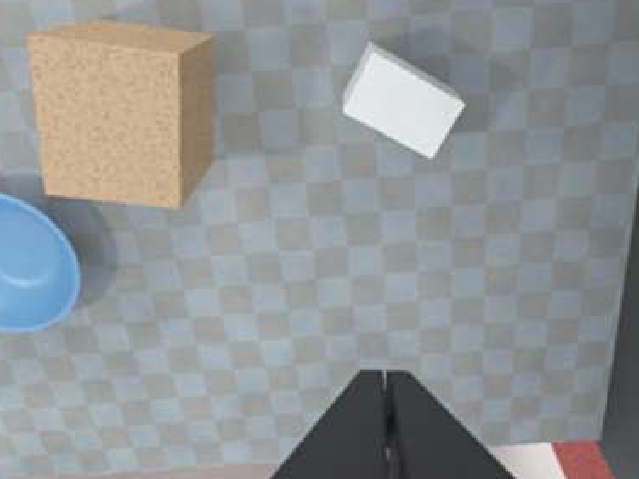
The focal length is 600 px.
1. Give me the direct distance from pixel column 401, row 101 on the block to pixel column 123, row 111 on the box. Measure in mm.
140
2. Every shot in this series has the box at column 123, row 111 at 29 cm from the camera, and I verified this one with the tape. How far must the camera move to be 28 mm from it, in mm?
262
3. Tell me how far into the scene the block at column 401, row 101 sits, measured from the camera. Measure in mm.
320
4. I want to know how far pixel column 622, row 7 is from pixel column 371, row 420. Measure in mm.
318
